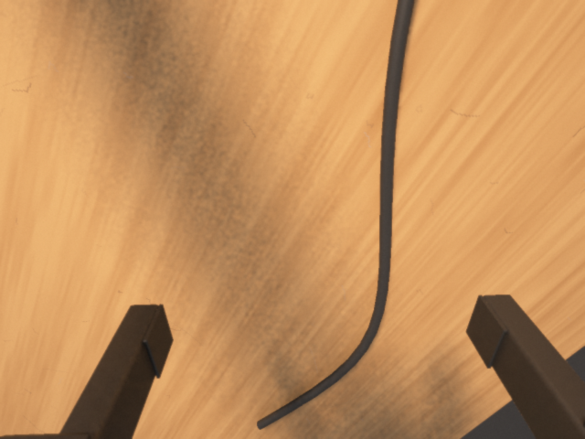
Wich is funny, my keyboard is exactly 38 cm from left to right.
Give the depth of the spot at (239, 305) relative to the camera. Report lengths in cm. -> Around 21.6 cm.
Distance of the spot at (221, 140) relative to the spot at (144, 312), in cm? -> The distance is about 9.1 cm.
